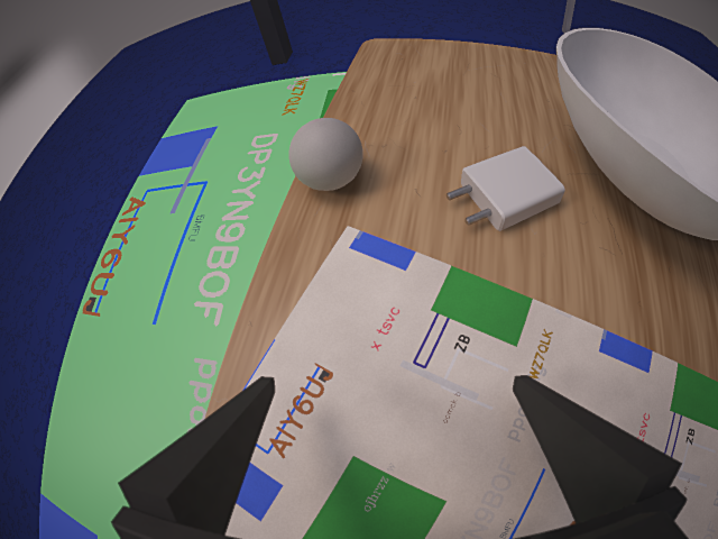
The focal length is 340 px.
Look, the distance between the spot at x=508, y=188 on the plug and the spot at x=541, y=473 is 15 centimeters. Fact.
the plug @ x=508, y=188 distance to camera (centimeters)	18
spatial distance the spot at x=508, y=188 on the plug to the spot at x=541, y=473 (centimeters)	15
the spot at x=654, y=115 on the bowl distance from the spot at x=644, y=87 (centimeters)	2.6
